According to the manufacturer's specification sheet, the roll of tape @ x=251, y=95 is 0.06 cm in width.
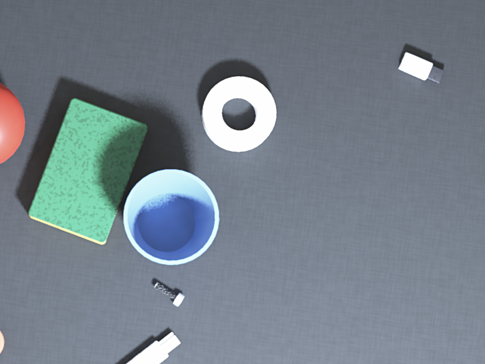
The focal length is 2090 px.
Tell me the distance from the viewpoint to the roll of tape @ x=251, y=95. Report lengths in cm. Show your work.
0.06 cm can't be right, so I'll go by the picture.
Physical size ≈ 6.5 cm
Edge pixels: (212, 140), (264, 87)
Apparent size = sqrt((264 - 212)^2 + (140 - 87)^2) = 74 px
Distance = focal length * physical size / apparent size = 2090 * 6.5 / 74 = 183.6 cm
